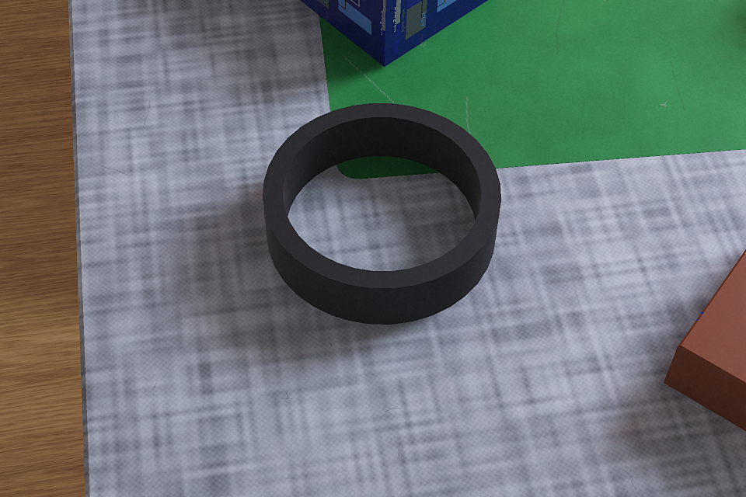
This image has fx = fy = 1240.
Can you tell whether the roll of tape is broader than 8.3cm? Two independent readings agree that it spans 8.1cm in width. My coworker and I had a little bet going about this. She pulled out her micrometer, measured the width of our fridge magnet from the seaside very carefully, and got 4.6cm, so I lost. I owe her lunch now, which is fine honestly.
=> no
